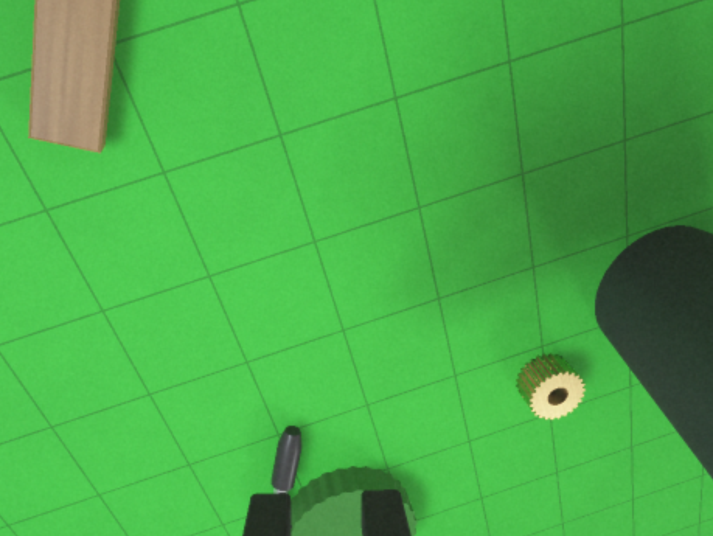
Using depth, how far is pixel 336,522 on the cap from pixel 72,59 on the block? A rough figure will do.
Approximately 20 cm.
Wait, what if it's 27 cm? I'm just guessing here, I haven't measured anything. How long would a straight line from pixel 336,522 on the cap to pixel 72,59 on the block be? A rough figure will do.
Approximately 20 cm.
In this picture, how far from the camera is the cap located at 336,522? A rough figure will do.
Approximately 26 cm.
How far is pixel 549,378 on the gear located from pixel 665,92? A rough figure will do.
Approximately 11 cm.
